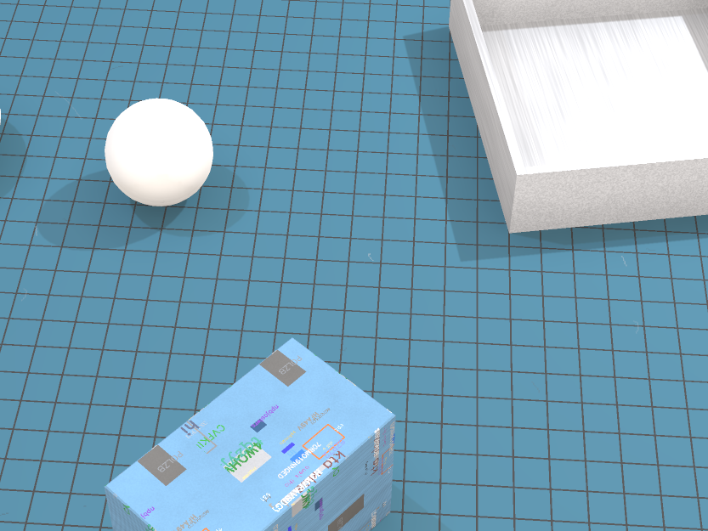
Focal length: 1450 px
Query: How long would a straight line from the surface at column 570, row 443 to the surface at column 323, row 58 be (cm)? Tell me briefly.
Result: My estimate is 35.5 cm.
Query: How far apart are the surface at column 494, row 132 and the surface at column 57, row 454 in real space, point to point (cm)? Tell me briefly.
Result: Around 33.9 cm, point to point.
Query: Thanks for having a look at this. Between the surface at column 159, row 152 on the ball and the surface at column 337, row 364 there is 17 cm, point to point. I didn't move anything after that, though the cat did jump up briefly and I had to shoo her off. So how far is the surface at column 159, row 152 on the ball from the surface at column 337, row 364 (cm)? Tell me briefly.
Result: I get 17 cm.
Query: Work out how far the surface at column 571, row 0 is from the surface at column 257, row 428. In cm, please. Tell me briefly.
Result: I get 47.9 cm.
